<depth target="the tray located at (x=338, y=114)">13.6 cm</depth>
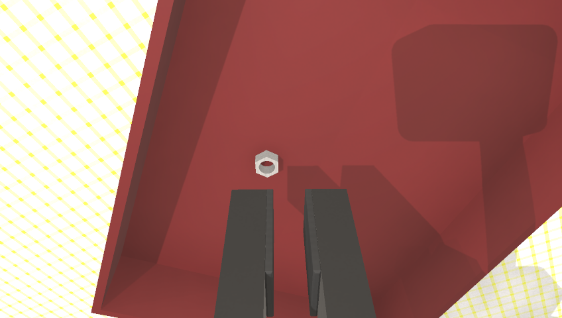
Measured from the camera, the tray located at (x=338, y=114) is 13.6 cm away.
